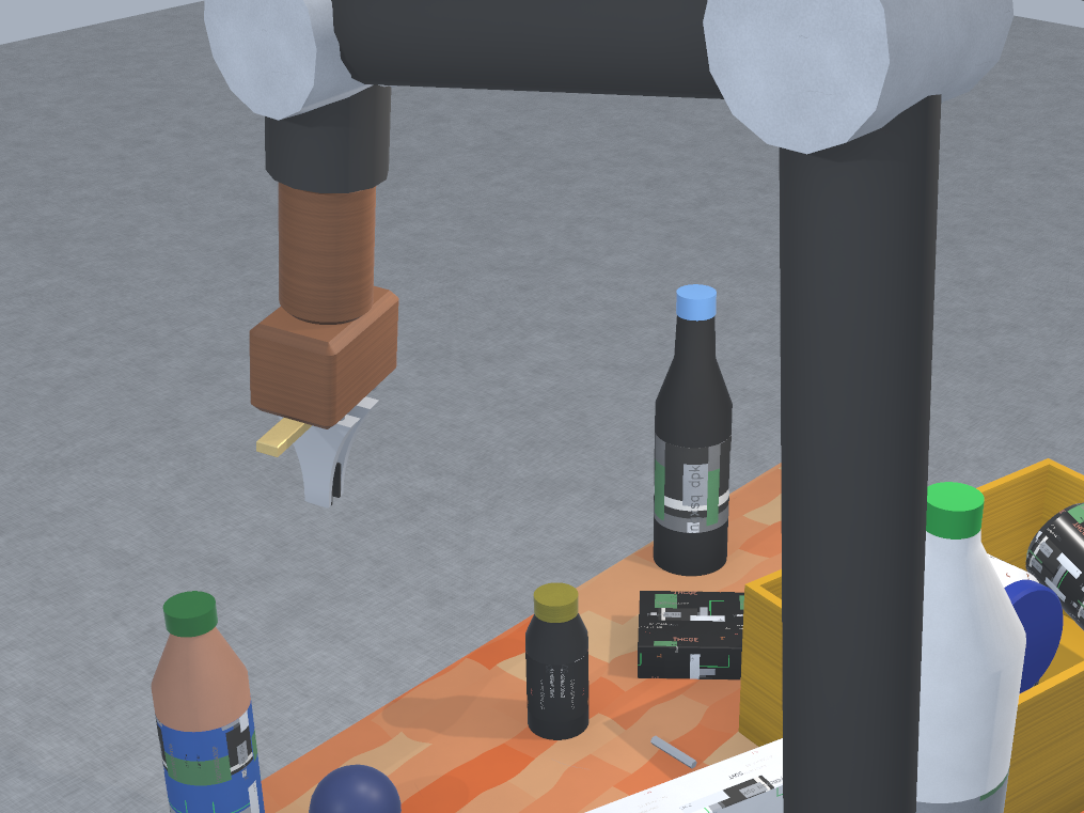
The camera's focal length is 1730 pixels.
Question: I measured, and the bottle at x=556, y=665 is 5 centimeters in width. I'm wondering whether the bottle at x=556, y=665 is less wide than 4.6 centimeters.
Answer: Nope.

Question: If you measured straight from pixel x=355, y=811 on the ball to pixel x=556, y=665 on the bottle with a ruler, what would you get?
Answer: 21.3 centimeters.

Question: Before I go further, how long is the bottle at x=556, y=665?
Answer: 13.4 centimeters.

